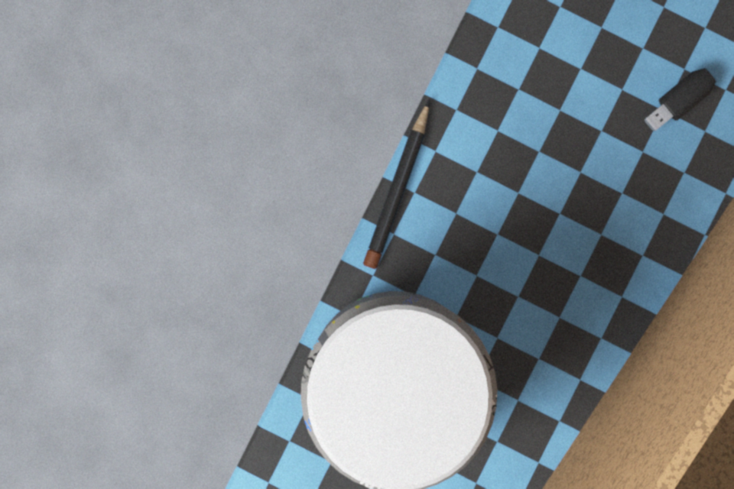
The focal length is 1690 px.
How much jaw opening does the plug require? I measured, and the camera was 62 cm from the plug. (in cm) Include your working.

Distance ≈ 62.0 cm (from the question)
Endpoints: (670, 89), (688, 110)
Span in pixels = √((688 − 670)² + (110 − 89)²) = 28 px
Actual span = distance × span in pixels ÷ focal length = 62.0 × 28 ÷ 1690 = 1.0 cm
